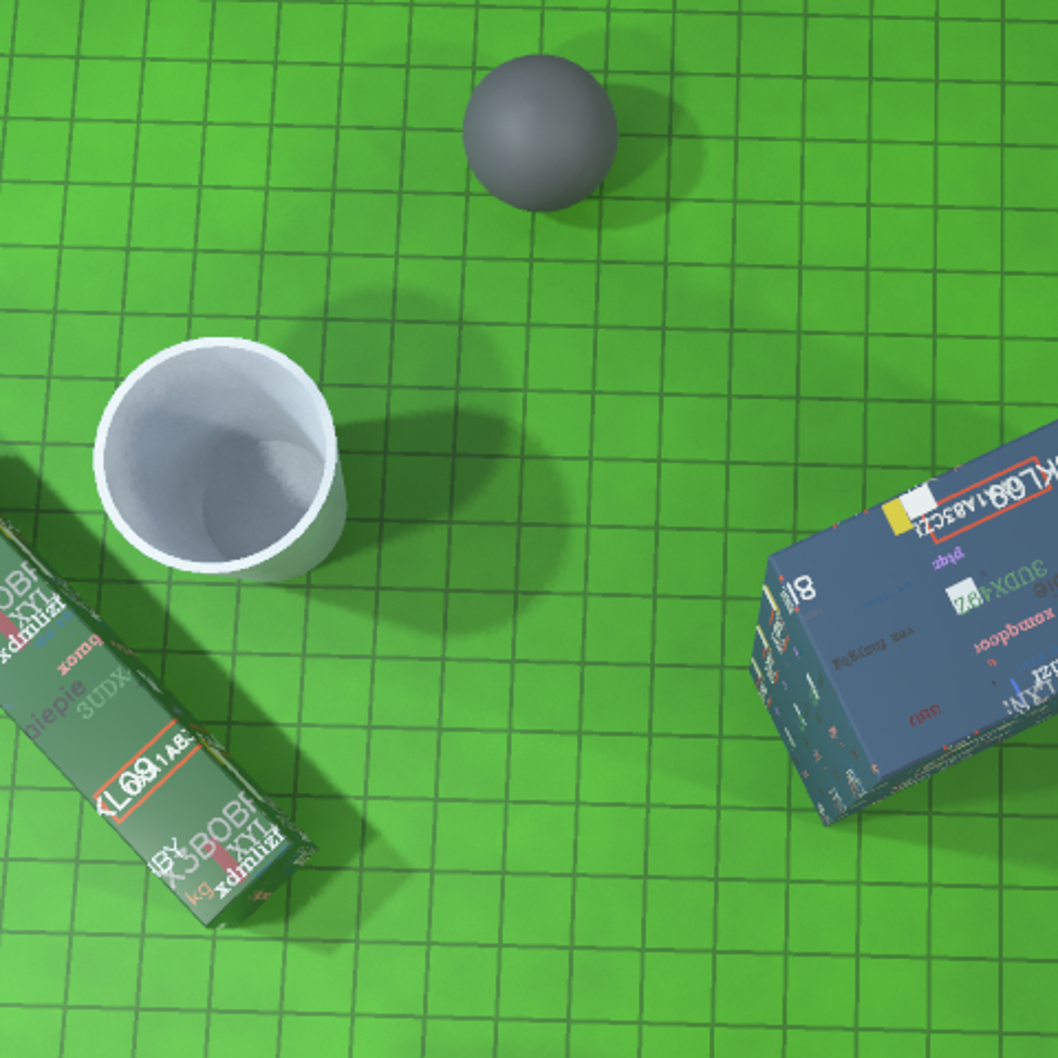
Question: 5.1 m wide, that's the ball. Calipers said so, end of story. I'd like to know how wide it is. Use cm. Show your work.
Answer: 5.1 m can't be right, so I'll go by the picture.
Distance ≈ 71.3 cm
Opposite edges: (463, 133), (616, 133)
Span in the image = 616 − 463 = 153 px
Focal length ≈ 2100 px
Physical span = distance × span in the image ÷ focal length = 71.3 × 153 ÷ 2100 = 5.2 cm
